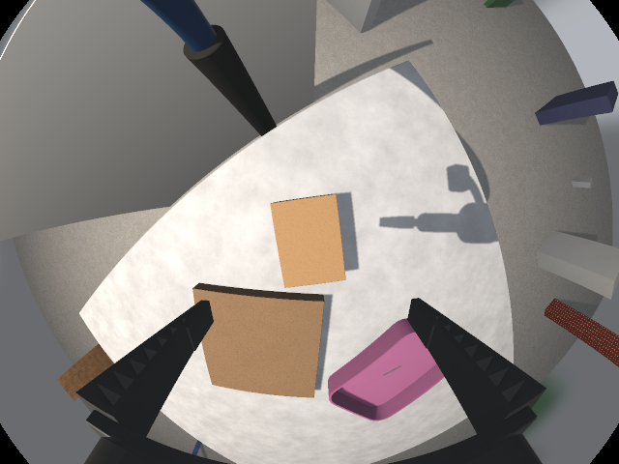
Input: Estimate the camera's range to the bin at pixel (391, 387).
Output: Approx. 43.1 cm
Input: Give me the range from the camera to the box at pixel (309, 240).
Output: Approx. 32 cm
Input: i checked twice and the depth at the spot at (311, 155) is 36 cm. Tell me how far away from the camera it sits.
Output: 36 cm
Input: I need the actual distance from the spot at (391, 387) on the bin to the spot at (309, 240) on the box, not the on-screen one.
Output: Approx. 44.2 cm
